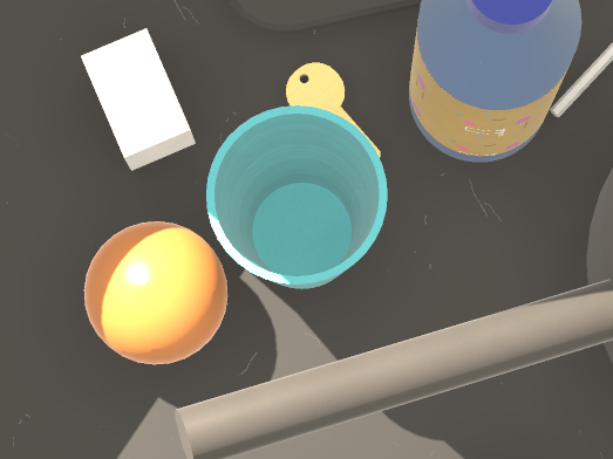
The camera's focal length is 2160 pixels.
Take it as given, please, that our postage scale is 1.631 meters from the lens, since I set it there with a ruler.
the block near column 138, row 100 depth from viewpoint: 0.867 meters
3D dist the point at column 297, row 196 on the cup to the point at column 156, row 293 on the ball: 0.088 meters
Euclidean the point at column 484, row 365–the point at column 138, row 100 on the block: 0.189 meters
